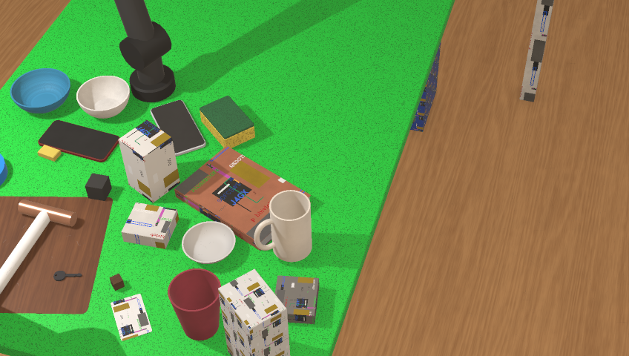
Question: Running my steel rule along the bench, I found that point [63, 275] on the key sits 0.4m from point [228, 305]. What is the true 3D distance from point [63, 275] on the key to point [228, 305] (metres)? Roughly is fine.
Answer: 0.4

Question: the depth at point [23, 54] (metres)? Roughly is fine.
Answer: 3.6

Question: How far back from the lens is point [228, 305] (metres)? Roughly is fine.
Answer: 1.5

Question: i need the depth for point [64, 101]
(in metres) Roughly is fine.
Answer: 2

